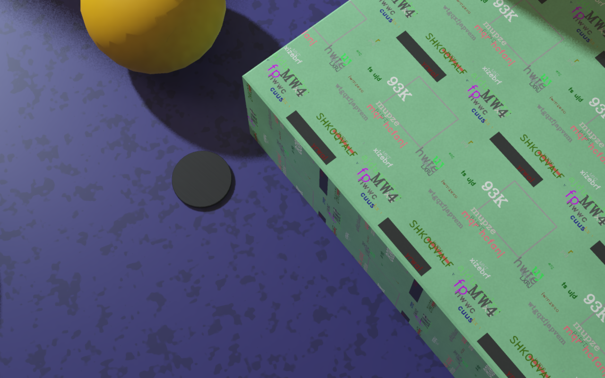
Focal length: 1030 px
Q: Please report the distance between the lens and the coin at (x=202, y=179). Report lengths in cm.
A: Approximately 43.1 cm
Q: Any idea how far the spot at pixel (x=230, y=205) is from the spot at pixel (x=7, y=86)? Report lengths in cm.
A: Approximately 11.2 cm
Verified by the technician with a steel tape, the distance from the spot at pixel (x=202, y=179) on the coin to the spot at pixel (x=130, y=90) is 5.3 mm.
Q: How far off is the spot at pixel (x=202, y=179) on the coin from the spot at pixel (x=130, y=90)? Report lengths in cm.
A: 5.3 mm can't be right. It looks like about 5.3 cm.
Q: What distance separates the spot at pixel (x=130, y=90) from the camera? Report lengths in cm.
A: Approximately 44.7 cm
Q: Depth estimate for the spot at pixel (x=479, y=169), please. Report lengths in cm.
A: Approximately 37.2 cm
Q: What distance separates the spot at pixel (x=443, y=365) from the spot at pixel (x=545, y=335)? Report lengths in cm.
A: Approximately 6.4 cm
